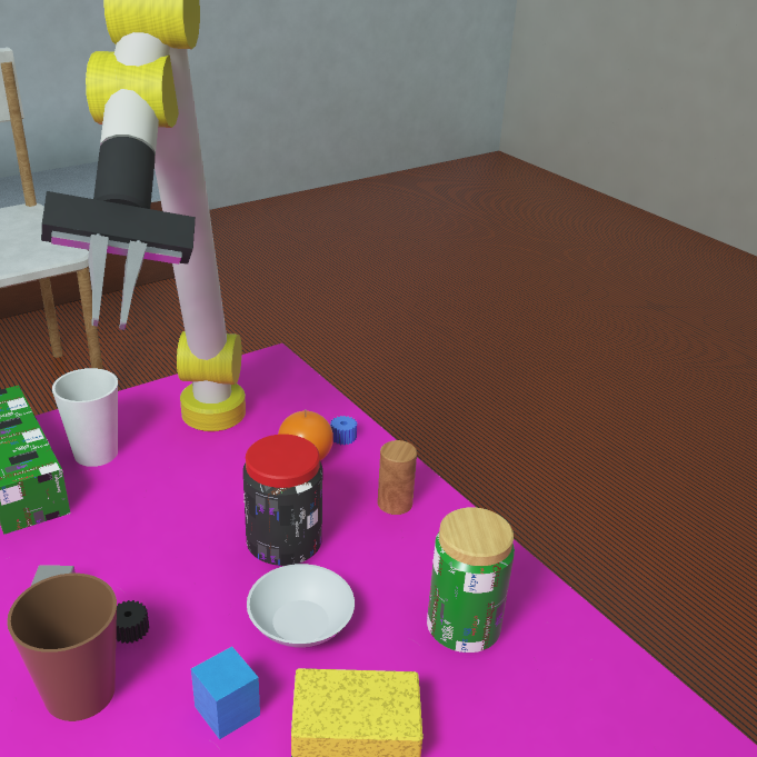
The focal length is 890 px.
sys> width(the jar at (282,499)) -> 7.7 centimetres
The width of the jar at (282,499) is 7.7 centimetres.
